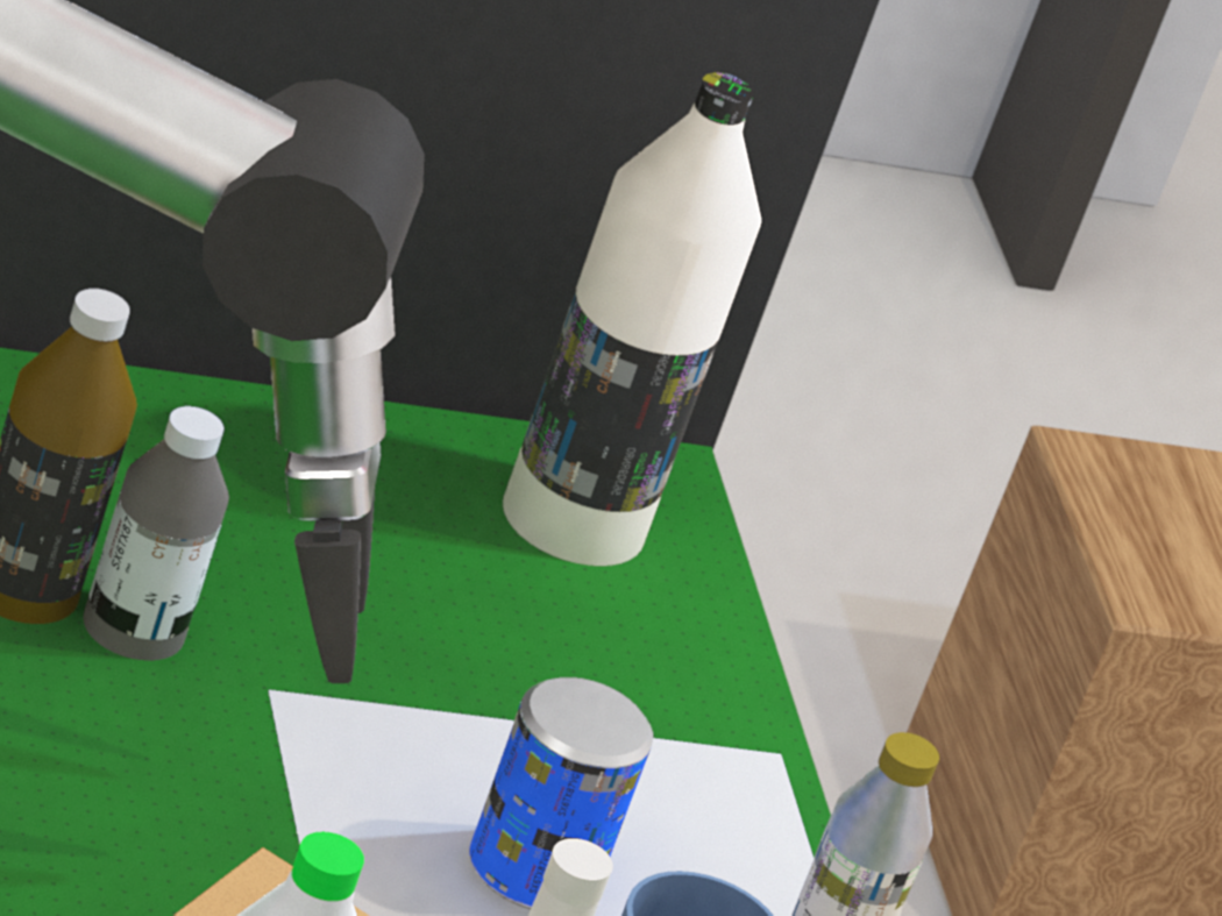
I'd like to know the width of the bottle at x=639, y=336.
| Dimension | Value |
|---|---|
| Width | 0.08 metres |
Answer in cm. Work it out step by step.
Physical size ≈ 8.0 cm, as given
Answer: 8.0 cm
